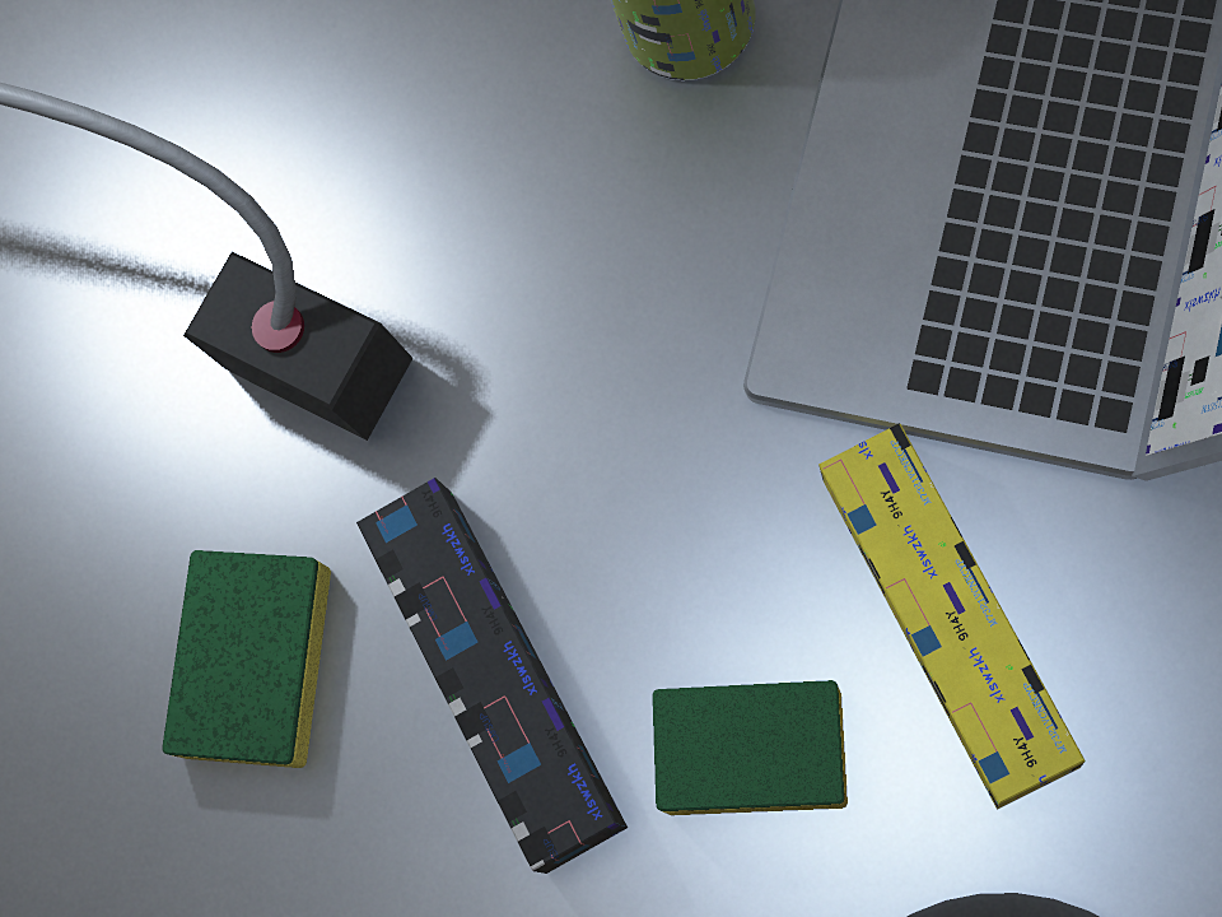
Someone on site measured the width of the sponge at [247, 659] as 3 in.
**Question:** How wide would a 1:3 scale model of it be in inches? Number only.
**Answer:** 1

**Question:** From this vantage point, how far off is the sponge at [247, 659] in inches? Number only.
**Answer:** 39.8

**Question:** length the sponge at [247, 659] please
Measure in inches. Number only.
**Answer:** 4.3

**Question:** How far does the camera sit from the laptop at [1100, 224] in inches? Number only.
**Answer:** 39.7

